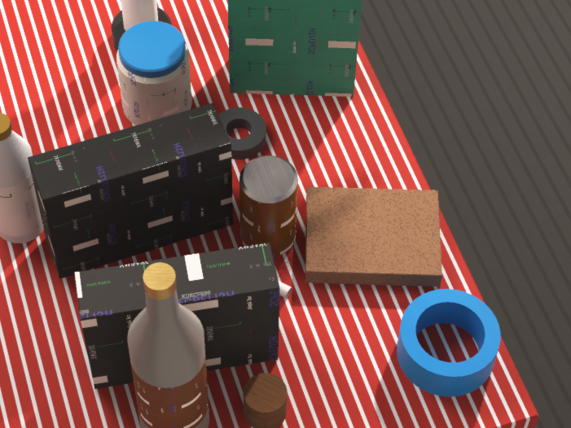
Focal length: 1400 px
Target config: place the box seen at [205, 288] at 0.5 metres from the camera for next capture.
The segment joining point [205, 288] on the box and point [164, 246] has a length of 0.2 metres.
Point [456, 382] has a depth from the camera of 1.5 metres.
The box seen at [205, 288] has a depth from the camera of 1.5 metres.
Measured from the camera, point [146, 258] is 1.7 metres away.
